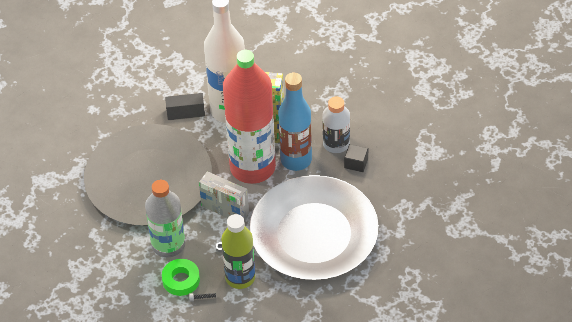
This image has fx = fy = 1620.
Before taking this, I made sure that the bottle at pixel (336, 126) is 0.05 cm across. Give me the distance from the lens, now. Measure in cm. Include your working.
0.05 cm can't be right, so I'll go by the picture.
Physical size: about 5.1 cm
Endpoints: (322, 124), (349, 124)
Size in the image = 349 - 322 = 27 px
Depth = focal length * physical size / size in the image = 1620 * 5.1 / 27 = 306.0 cm
